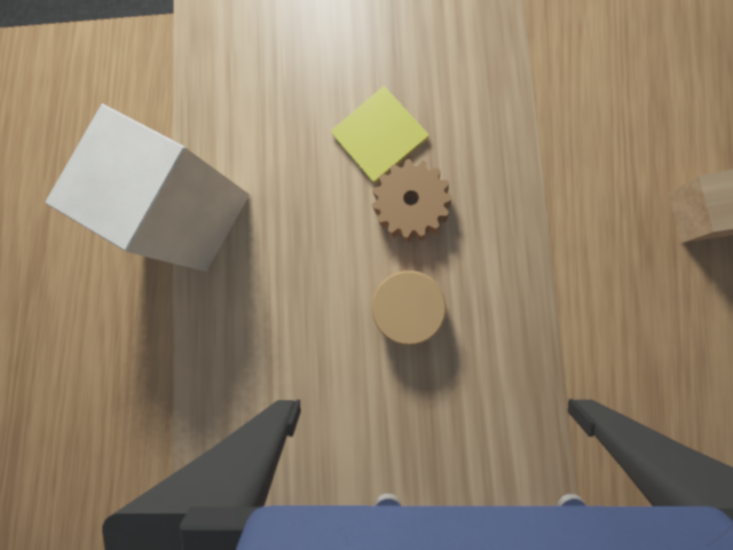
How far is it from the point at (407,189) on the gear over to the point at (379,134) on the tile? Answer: 4.8cm
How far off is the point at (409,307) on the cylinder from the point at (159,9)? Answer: 141cm
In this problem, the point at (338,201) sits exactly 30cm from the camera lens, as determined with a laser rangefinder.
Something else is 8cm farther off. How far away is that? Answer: 38cm
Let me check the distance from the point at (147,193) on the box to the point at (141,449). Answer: 18.2cm
